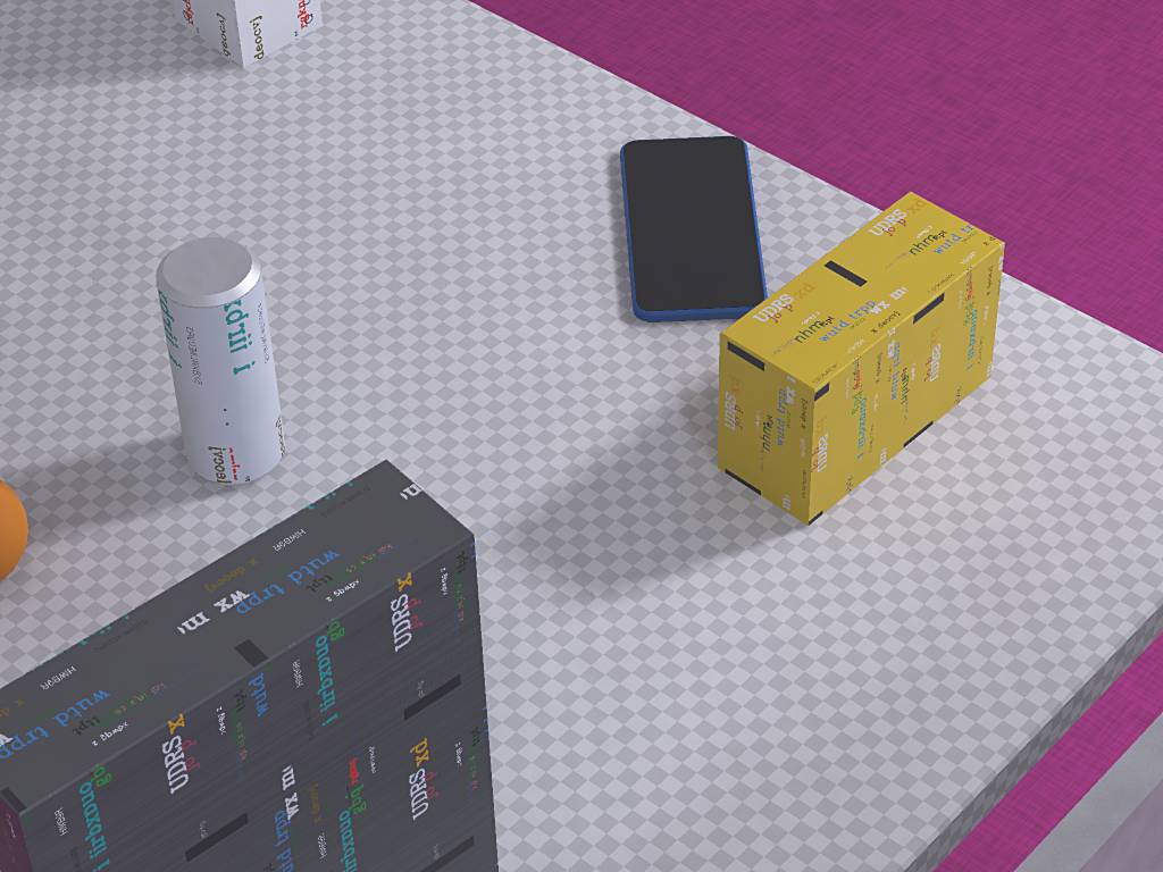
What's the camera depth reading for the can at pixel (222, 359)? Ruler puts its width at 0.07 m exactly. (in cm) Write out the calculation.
Actual size ≈ 7.0 cm (given)
Endpoints: (172, 367), (272, 353)
Apparent size = √((272 − 172)² + (367 − 353)²) = 101 px
Focal length ≈ 2830 px
Depth = focal length × actual size ÷ apparent size = 2830 × 7.0 ÷ 101 = 196.1 cm
